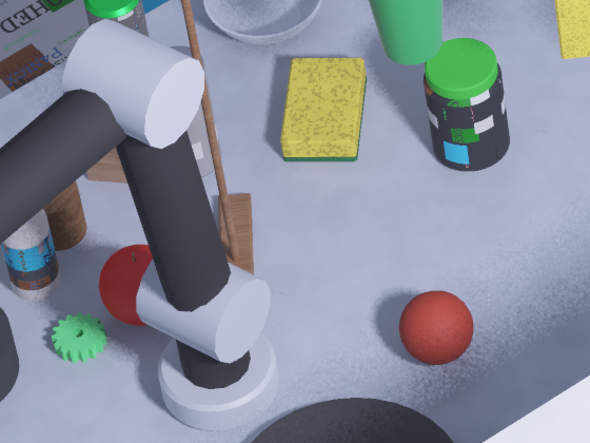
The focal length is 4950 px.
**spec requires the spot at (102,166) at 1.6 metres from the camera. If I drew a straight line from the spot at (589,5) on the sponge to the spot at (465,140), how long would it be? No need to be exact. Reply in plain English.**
About 0.3 metres, straight-line.

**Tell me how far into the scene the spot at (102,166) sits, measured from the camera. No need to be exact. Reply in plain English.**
4.6 metres from the camera.

